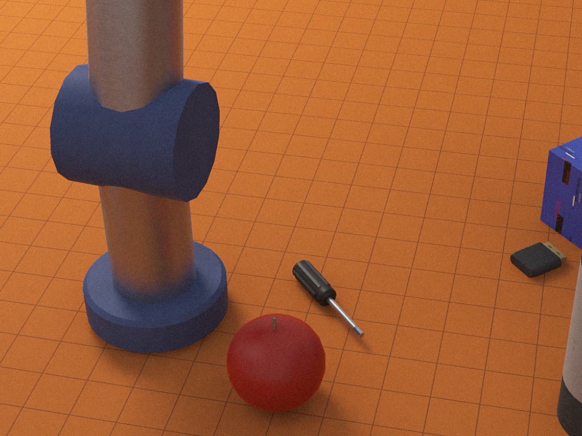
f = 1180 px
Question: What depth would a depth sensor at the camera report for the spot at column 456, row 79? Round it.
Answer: 132cm.

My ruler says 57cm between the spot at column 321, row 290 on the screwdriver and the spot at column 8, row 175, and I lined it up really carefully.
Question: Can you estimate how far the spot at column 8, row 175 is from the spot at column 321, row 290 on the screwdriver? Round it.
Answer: 57cm.

